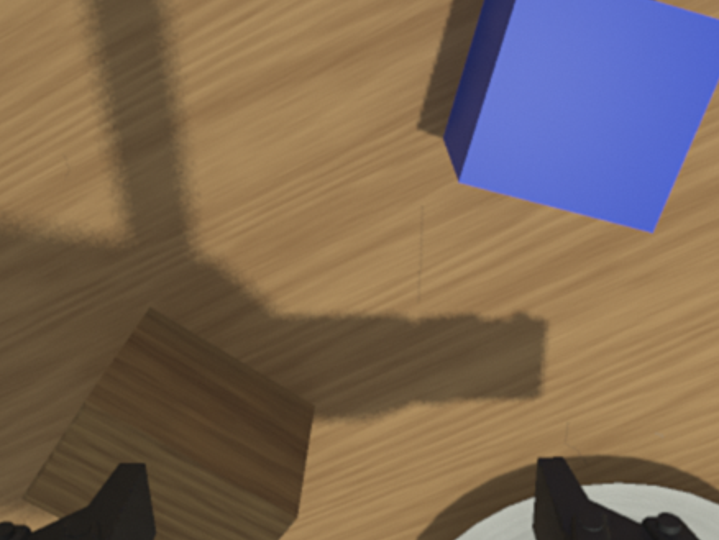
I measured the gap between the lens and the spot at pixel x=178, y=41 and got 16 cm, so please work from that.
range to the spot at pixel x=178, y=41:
16 cm
